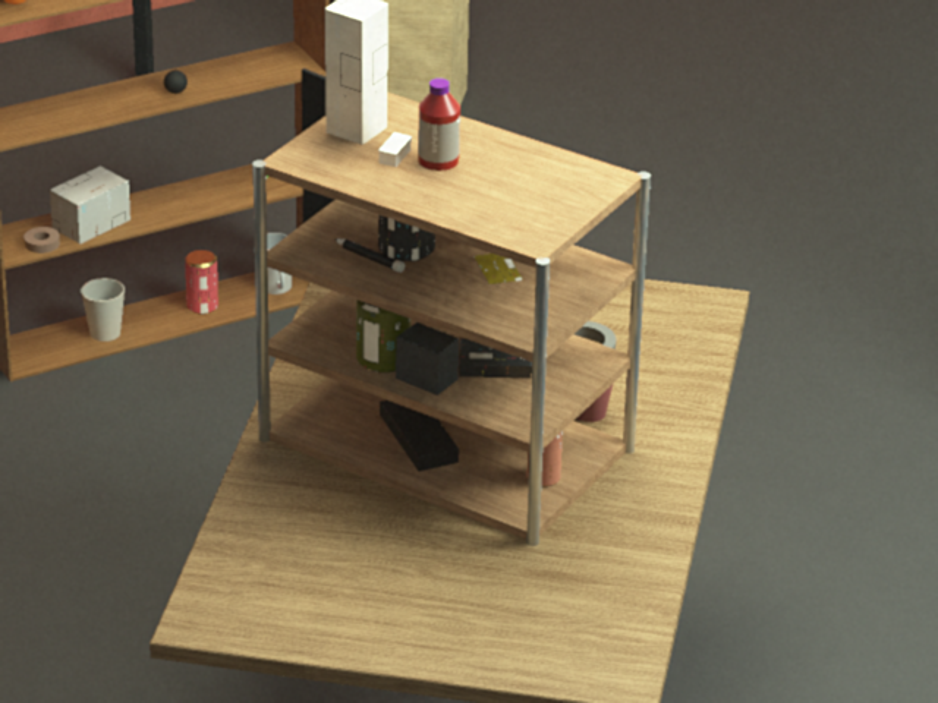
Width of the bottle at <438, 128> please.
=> 0.2 ft
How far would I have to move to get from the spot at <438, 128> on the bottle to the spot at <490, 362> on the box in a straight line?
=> 1.3 ft
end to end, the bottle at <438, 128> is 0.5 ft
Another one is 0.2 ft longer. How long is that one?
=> 0.7 ft
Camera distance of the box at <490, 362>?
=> 17.3 ft
